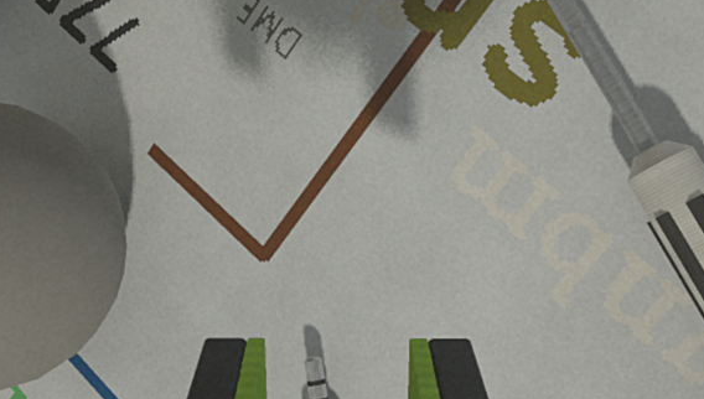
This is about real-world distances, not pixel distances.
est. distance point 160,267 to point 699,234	4.2 inches.
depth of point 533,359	6.3 inches.
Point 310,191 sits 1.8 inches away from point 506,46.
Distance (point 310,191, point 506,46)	1.8 inches.
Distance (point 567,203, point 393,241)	1.3 inches.
